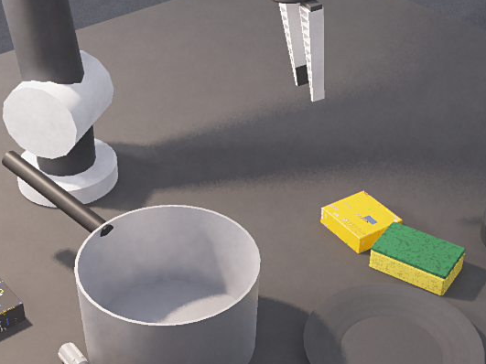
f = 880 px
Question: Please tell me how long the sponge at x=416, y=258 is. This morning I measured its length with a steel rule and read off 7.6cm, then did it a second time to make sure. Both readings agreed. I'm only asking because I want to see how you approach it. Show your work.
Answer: Real size = 7.6 cm, as given
Answer: 7.6 cm
